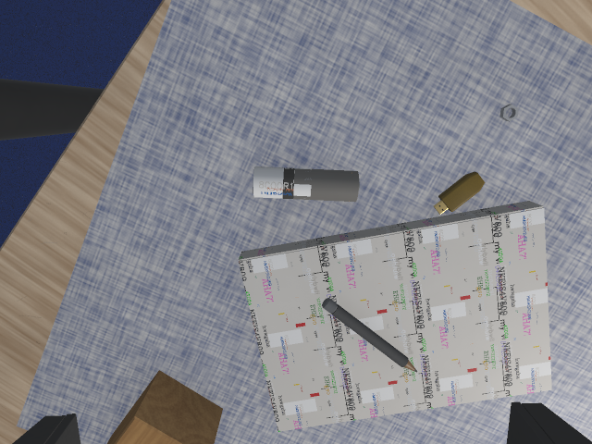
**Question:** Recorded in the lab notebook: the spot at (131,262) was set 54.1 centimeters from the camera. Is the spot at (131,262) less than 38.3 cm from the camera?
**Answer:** no

